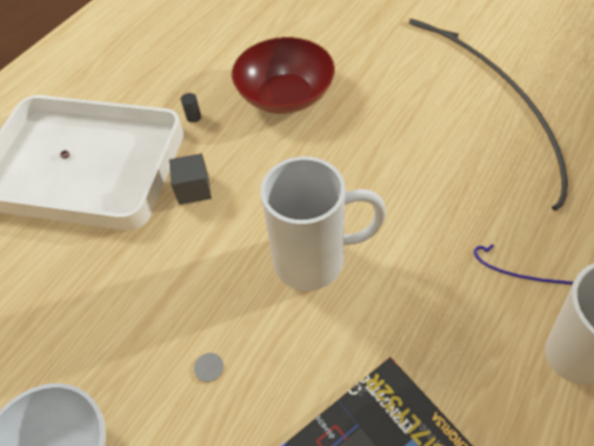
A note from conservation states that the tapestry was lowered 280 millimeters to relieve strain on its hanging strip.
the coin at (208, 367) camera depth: 472 millimeters
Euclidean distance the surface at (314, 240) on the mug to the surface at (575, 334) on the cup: 201 millimeters
